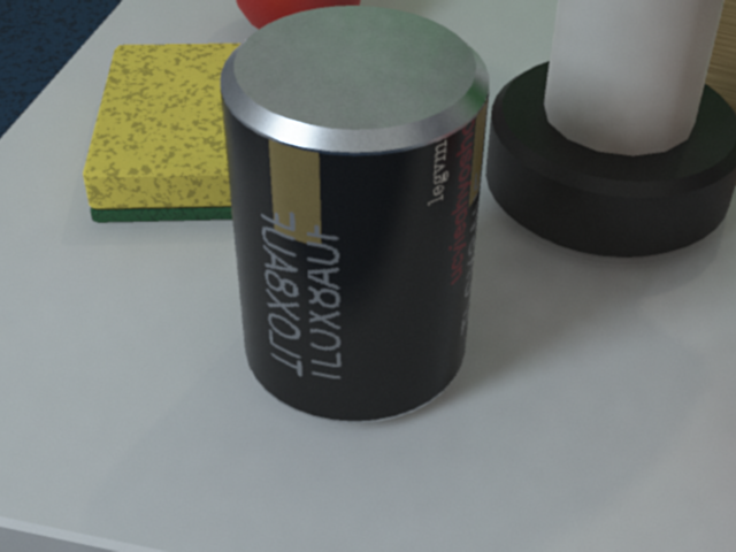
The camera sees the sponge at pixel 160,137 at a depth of 42.1 centimetres.
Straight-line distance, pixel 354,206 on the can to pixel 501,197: 14.7 centimetres.
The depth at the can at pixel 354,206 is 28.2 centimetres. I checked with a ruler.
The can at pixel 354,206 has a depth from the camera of 28.2 centimetres.
